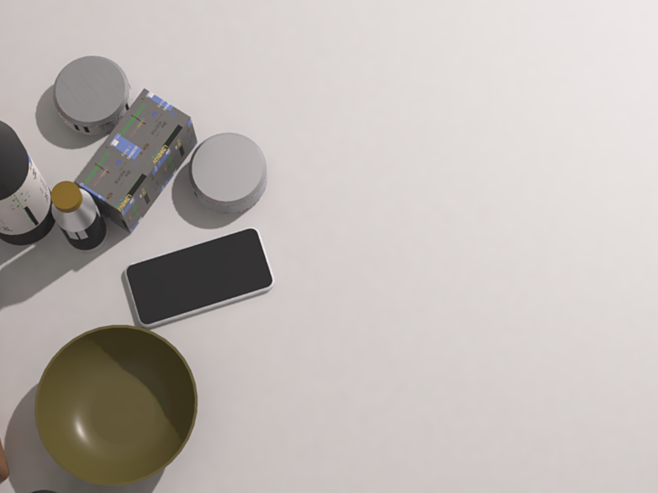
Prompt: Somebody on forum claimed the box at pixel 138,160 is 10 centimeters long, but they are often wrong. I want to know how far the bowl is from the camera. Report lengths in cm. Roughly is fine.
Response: 156 centimeters

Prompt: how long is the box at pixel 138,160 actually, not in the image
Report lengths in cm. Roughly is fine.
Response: 14 centimeters

